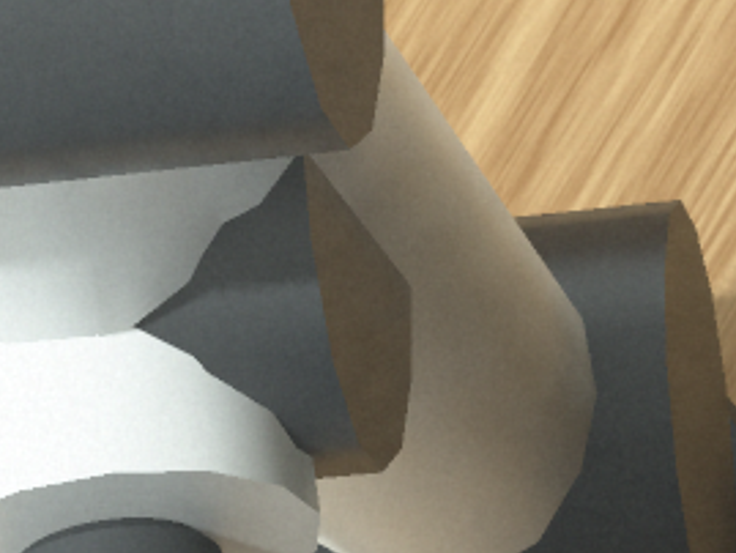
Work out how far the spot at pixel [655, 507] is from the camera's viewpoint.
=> 1.48m
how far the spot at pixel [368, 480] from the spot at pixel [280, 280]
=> 0.19m
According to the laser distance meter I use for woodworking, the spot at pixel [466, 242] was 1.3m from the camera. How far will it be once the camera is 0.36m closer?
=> 0.94m
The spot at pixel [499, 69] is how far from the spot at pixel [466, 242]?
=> 0.38m
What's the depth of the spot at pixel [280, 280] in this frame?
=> 1.18m
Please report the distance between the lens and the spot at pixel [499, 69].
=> 1.67m
